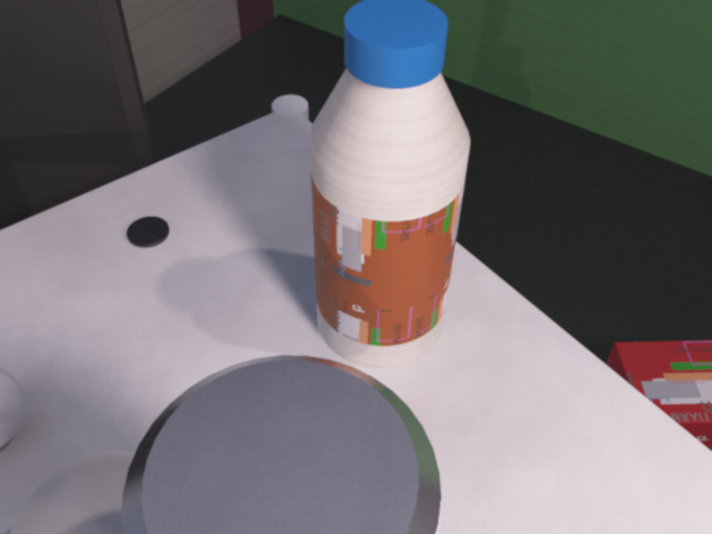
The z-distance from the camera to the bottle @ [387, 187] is 232 mm.
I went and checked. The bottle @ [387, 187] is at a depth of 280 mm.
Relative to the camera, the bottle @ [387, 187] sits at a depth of 280 mm.
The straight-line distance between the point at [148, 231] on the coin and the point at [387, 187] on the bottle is 190 mm.
